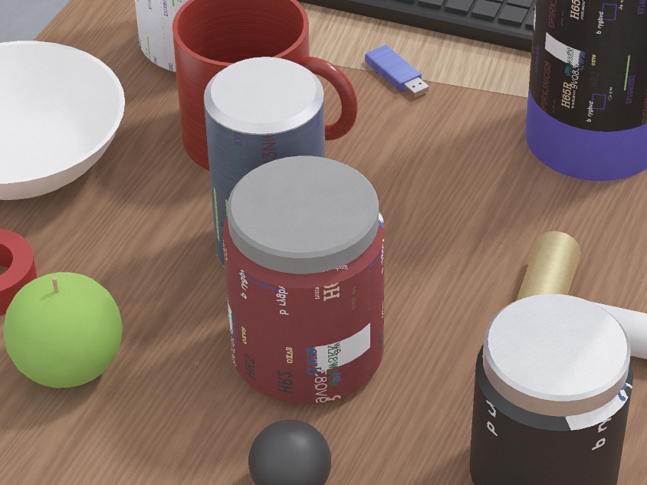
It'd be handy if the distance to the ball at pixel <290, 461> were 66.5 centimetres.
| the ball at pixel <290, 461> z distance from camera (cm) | 88.7 |
